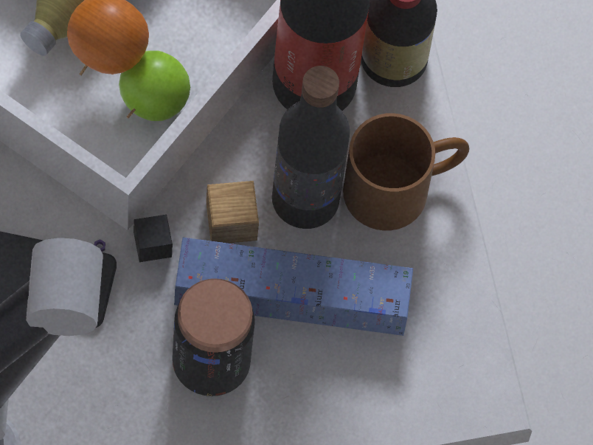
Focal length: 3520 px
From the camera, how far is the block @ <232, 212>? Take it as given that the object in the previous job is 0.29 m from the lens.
3.05 m
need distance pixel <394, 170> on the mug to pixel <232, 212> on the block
0.16 m
